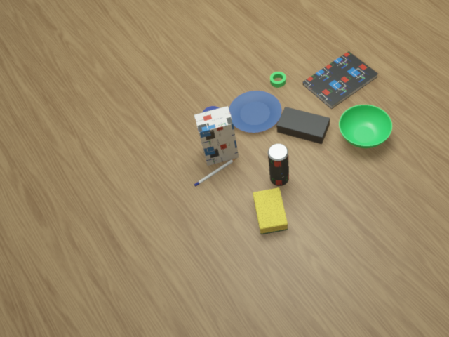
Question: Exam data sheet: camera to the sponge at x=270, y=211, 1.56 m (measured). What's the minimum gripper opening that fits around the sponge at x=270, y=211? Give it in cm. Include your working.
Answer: Depth = 156.0 cm (from the question)
Edges: (257, 213), (284, 208)
Span in the image = √((284 − 257)² + (213 − 208)²) = 27 px
Focal length ≈ 550 px
Physical span = depth × span in the image ÷ focal length = 156.0 × 27 ÷ 550 = 7.7 cm
